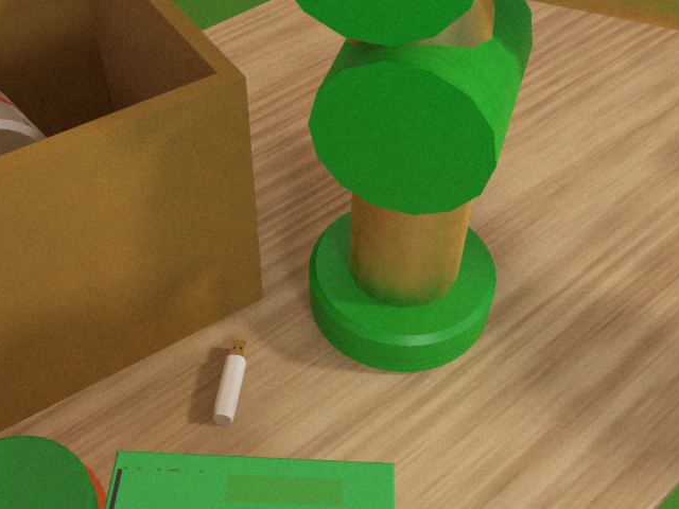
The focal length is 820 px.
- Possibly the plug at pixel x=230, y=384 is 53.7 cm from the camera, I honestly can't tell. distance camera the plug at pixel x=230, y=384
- 45.8 cm
